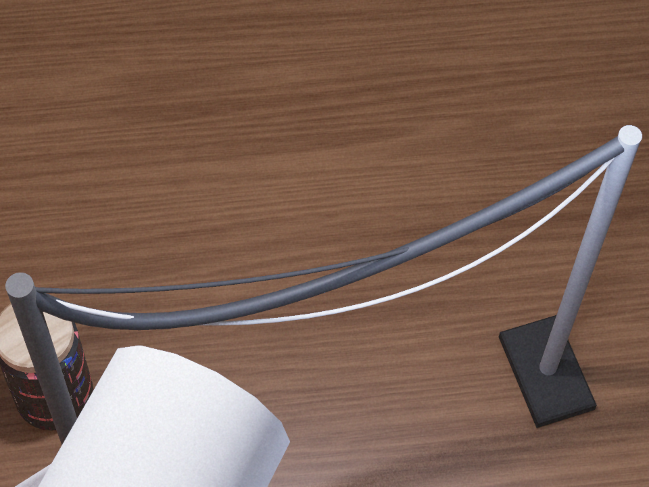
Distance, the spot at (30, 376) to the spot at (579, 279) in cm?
44.5 centimeters

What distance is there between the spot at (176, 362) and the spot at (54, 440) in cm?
66.1 centimeters

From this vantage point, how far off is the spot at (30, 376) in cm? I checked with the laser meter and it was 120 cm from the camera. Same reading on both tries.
120 centimeters

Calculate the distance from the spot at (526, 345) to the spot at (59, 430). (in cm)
41.9 centimeters

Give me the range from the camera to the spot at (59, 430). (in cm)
109.2 centimeters

